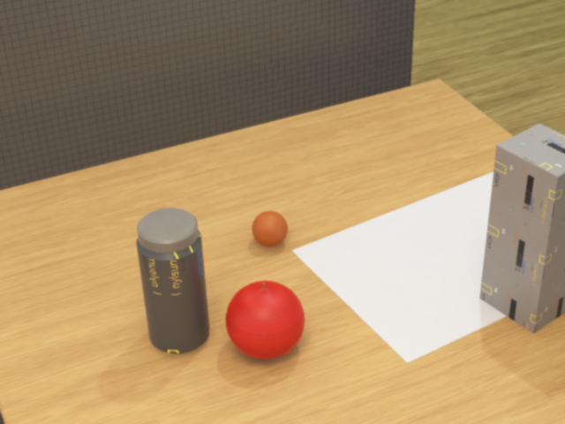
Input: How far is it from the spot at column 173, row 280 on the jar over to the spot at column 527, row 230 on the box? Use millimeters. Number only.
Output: 357
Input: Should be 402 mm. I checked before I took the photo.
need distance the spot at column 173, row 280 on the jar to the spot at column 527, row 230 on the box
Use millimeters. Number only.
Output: 402
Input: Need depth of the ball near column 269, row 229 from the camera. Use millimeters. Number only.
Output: 1325
